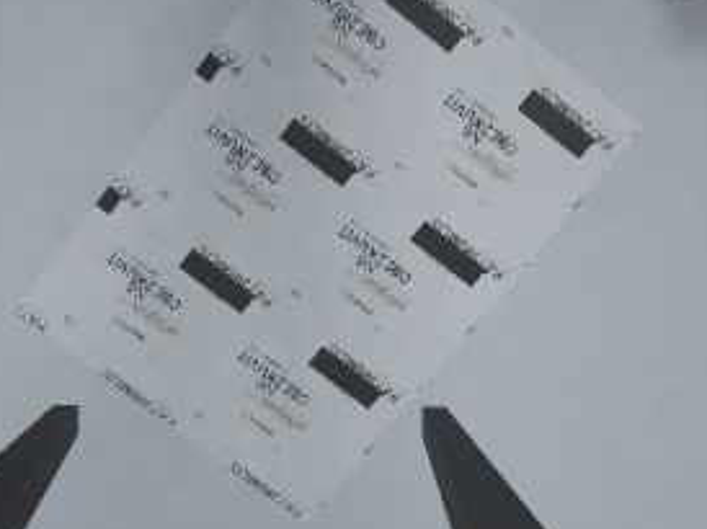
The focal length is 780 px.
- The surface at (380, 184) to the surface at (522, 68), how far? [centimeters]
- approximately 9.8 cm
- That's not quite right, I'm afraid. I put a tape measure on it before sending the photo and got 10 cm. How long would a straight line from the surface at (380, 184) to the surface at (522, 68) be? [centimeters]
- 10 cm
